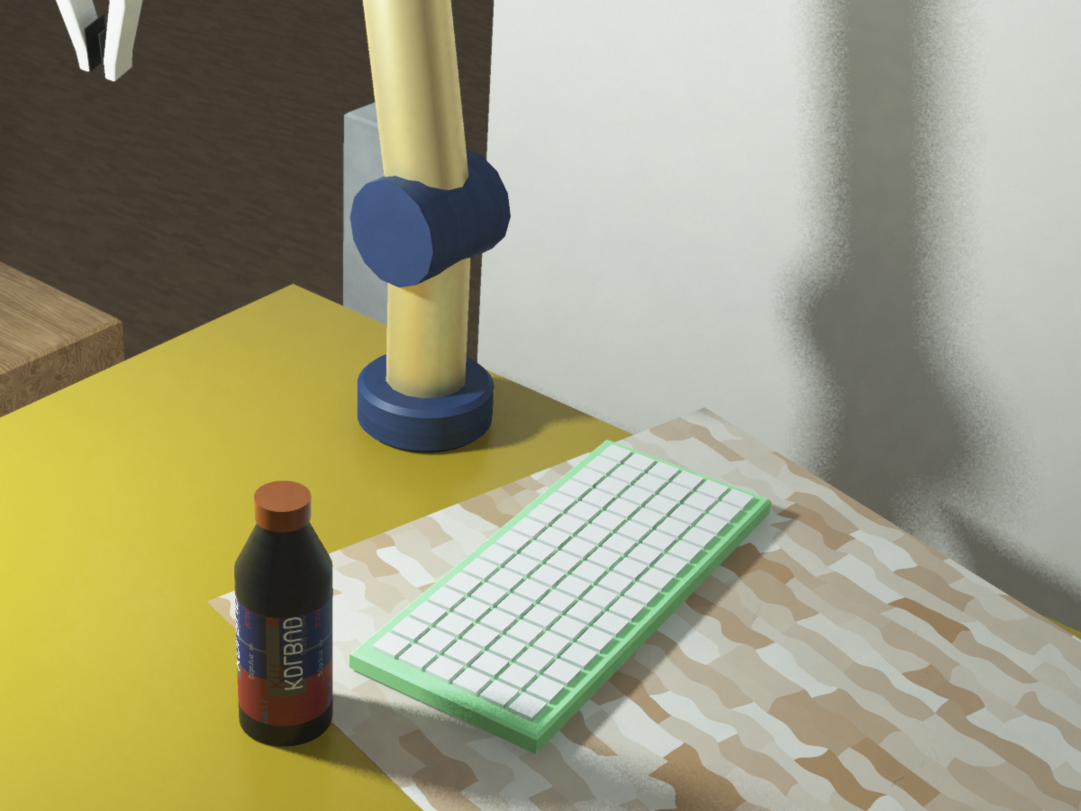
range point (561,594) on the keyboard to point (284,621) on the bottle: 21.5 centimeters
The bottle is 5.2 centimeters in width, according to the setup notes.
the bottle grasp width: 5.2 centimeters
